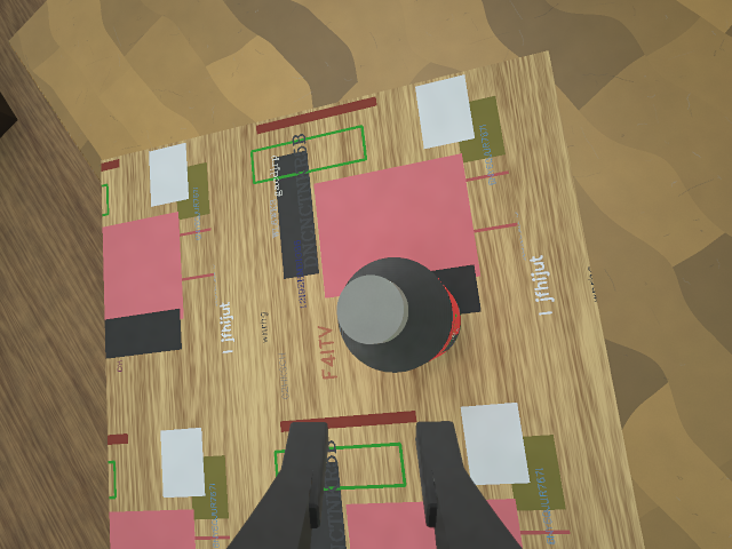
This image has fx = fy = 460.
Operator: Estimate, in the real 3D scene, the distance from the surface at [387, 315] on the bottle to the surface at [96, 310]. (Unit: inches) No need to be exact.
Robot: About 50 inches
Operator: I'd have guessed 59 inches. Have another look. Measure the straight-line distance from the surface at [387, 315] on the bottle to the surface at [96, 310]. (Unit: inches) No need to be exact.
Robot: About 50 inches
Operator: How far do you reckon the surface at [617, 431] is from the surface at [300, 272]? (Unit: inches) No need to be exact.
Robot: About 11 inches
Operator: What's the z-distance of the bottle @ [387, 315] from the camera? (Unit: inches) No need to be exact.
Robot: About 8 inches
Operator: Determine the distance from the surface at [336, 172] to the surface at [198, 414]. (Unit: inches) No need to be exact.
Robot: About 10 inches
